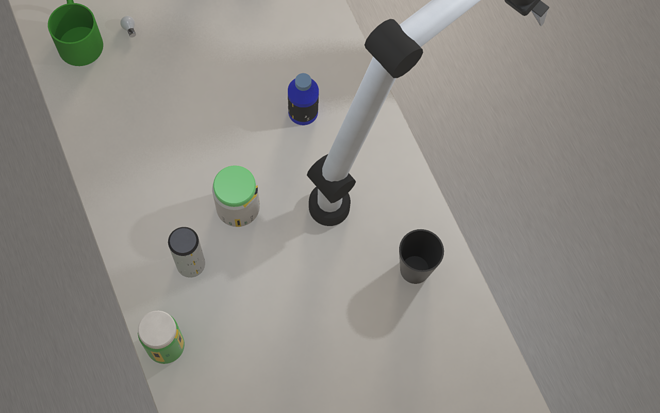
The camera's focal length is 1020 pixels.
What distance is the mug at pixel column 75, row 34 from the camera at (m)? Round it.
2m
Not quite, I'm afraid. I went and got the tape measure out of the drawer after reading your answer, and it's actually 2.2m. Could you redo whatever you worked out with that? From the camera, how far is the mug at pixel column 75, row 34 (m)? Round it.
2.2m
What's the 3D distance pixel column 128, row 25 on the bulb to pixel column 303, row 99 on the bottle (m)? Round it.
0.4m
